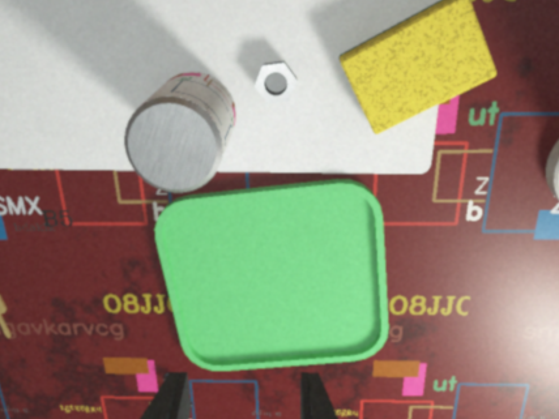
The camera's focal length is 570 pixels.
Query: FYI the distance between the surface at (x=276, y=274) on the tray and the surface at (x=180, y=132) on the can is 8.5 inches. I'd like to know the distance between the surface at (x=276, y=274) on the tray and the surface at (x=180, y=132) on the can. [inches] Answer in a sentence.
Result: Measured in 3D, the distance from the surface at (x=276, y=274) on the tray to the surface at (x=180, y=132) on the can is 8.5 inches.
